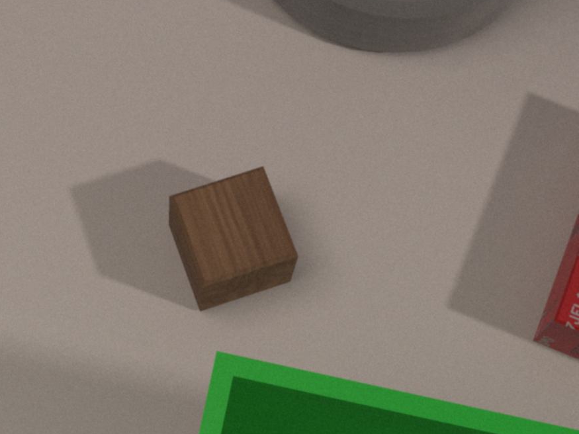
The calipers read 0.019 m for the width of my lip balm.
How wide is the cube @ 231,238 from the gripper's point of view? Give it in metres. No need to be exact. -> ~0.04 m
